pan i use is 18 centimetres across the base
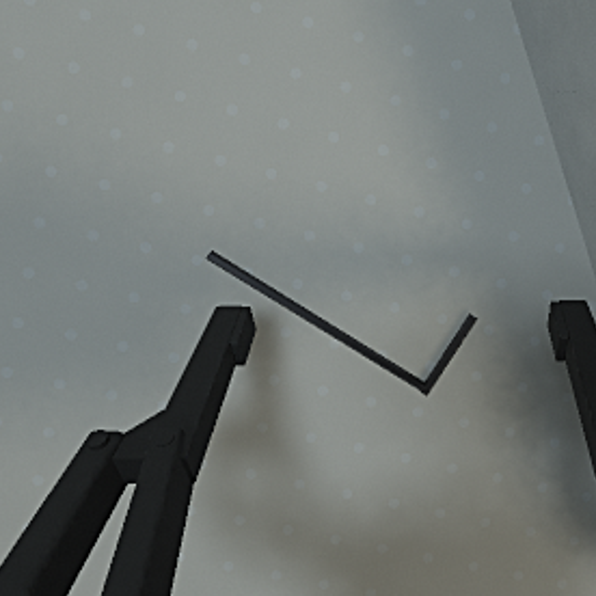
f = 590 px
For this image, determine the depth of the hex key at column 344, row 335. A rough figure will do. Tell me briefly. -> Roughly 19 centimetres from the viewpoint.
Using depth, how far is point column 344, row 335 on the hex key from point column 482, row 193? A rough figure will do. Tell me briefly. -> Estimated: 6 centimetres.
